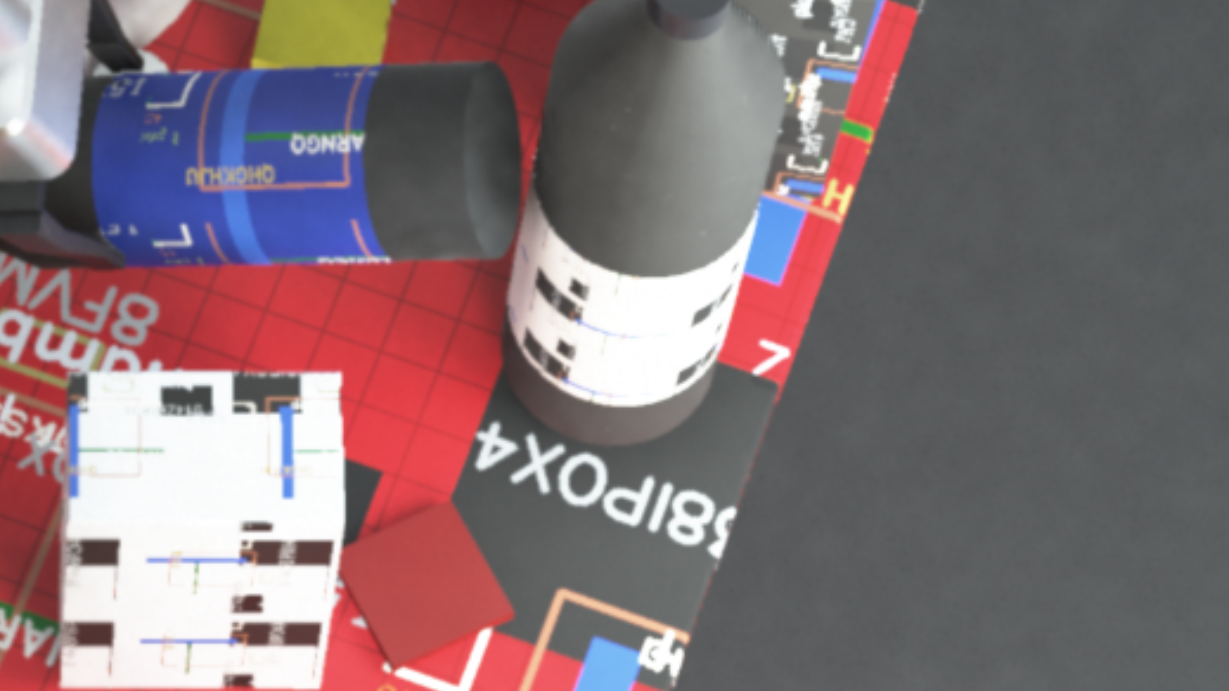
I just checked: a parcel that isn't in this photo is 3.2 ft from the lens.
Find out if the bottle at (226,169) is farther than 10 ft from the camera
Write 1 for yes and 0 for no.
0
